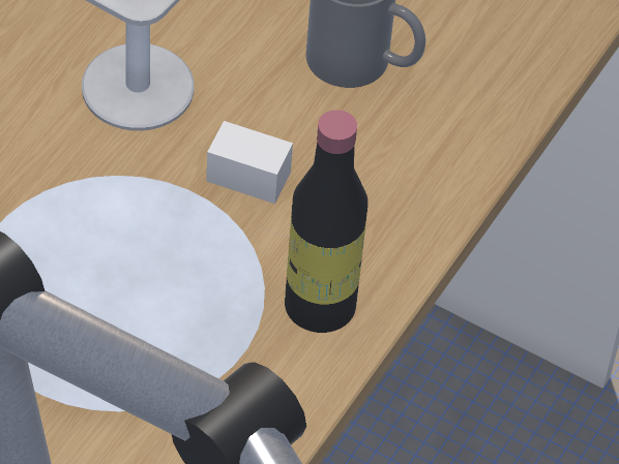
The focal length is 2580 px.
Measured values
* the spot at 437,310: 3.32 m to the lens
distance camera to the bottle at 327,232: 2.11 m
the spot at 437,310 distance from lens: 3.32 m
